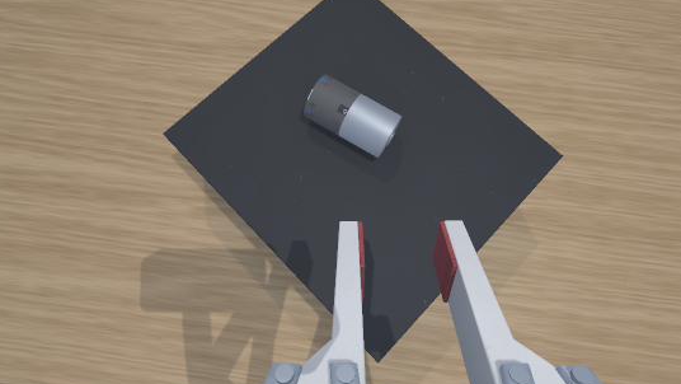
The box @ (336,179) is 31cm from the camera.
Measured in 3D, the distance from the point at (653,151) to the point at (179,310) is 56.3cm.
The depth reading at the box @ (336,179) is 31cm.
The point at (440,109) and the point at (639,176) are 28.2cm apart.
